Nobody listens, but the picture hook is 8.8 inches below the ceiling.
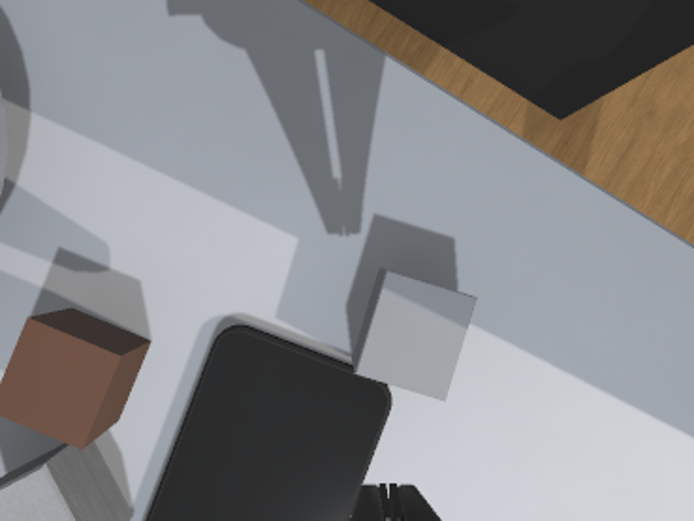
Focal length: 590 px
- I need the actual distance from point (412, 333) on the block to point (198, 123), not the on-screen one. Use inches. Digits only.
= 4.6
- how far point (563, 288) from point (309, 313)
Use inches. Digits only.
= 4
